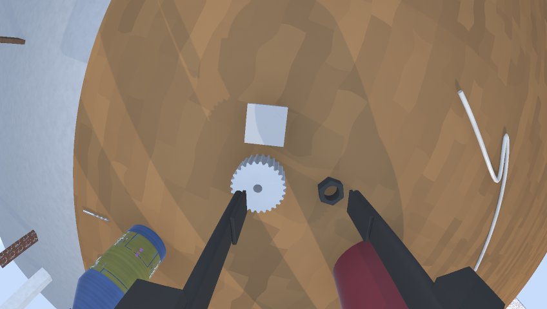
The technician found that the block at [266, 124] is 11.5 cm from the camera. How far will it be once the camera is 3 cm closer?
8.5 cm.
